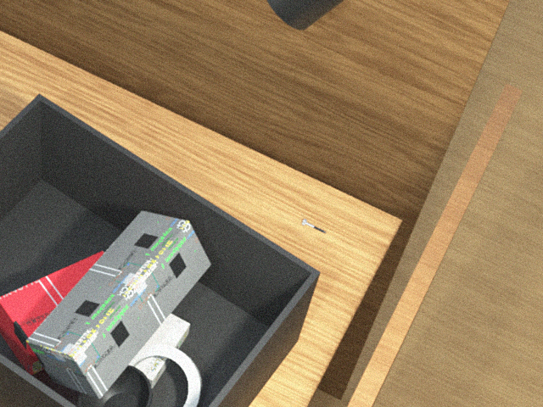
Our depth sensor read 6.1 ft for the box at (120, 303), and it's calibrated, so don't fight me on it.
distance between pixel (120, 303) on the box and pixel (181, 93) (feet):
2.8
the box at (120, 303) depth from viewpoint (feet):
6.1
